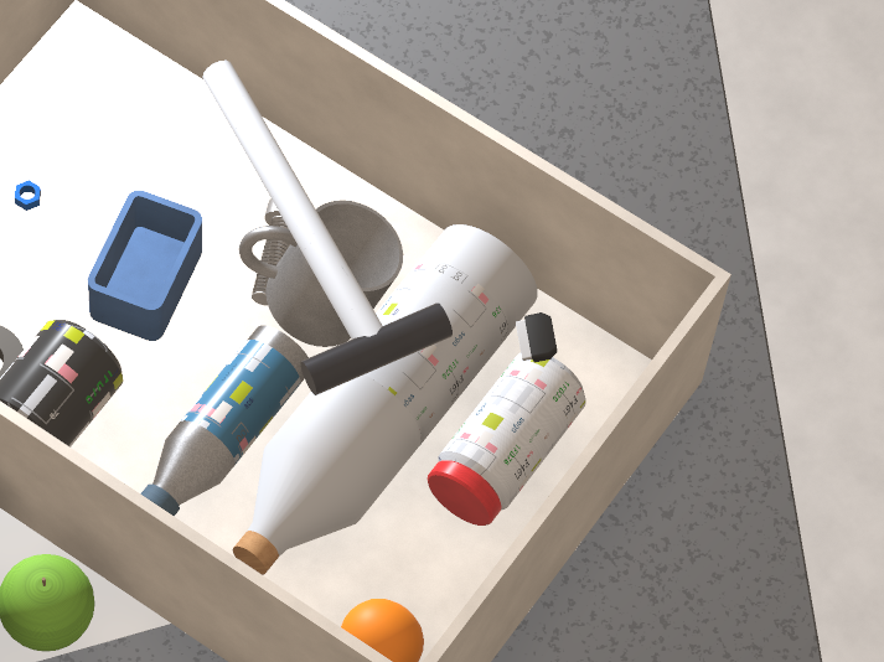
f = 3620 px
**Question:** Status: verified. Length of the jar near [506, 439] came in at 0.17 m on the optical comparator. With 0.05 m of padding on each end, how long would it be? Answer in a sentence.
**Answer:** That comes to 0.27 m.

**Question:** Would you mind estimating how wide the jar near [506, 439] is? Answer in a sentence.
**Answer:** The jar near [506, 439] measures 0.08 m across.

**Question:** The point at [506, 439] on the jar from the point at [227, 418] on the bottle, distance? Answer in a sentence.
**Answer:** Between the point at [506, 439] on the jar and the point at [227, 418] on the bottle, the distance is 0.26 m.

